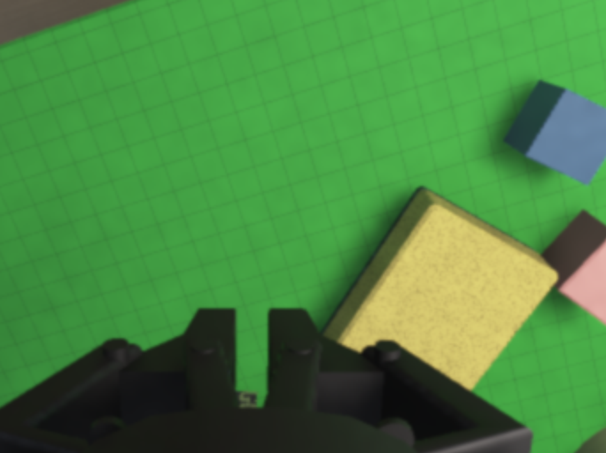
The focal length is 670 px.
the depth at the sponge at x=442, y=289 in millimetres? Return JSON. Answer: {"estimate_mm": 326}
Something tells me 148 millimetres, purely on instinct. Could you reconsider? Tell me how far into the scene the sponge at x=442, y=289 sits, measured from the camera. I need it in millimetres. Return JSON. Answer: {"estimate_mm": 326}
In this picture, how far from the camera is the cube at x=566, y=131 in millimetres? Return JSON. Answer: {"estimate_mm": 304}
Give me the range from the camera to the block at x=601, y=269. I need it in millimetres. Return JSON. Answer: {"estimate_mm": 323}
